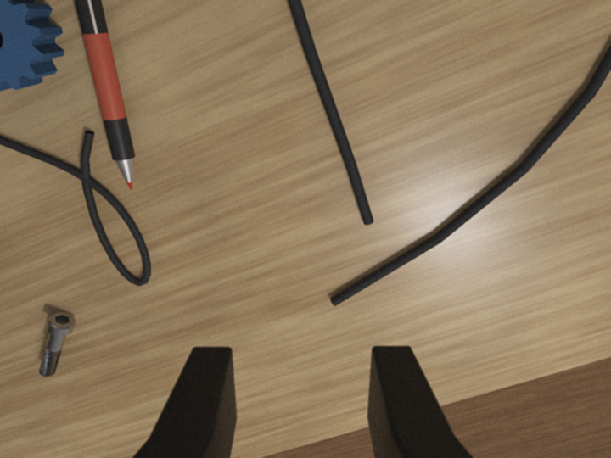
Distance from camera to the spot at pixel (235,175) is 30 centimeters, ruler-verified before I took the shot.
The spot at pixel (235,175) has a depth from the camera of 30 centimeters.
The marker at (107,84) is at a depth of 26.3 centimeters.
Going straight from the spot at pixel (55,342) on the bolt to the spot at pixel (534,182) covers 35.8 centimeters.
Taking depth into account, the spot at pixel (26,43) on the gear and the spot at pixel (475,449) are 213.9 centimeters apart.
